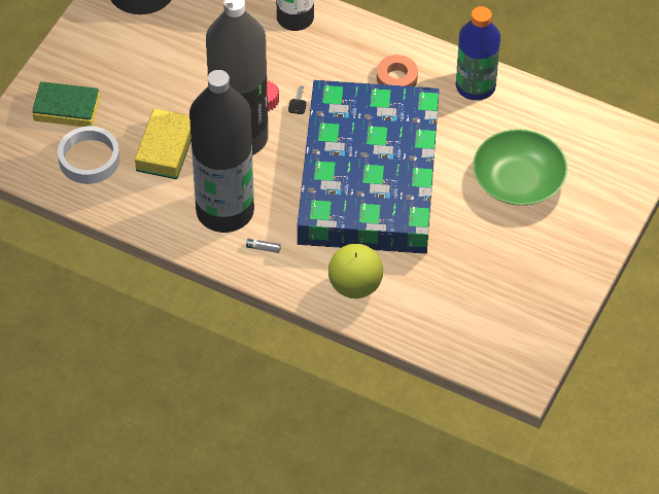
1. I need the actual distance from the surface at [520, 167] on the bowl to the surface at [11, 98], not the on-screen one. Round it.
0.8 meters.
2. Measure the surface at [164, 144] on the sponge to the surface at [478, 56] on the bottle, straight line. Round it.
0.5 meters.
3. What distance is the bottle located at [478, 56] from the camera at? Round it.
3.8 meters.
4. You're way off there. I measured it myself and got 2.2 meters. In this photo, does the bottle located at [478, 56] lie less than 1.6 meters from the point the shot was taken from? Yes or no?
No.
